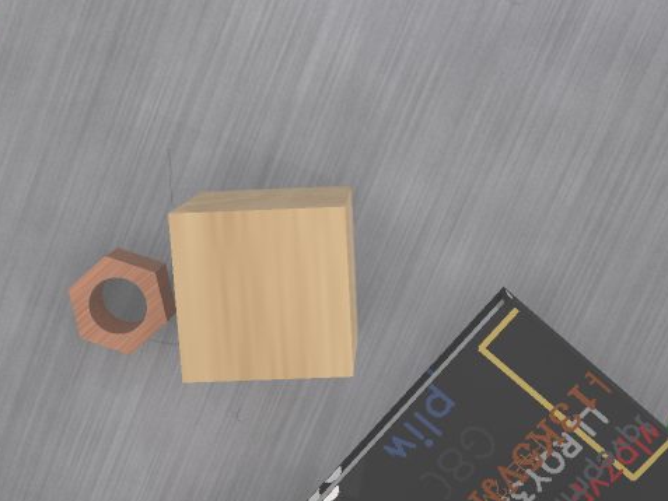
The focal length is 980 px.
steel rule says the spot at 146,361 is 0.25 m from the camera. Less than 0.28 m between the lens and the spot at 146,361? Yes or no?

Yes

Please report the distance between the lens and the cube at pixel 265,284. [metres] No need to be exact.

0.21

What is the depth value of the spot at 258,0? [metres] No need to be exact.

0.23

